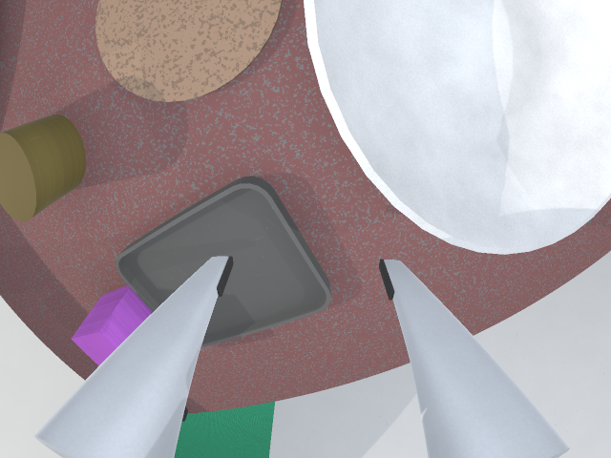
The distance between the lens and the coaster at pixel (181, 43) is 11 centimeters.
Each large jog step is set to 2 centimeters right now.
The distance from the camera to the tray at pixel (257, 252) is 16 centimeters.
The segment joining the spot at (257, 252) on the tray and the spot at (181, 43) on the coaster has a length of 12 centimeters.
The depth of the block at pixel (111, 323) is 15 centimeters.
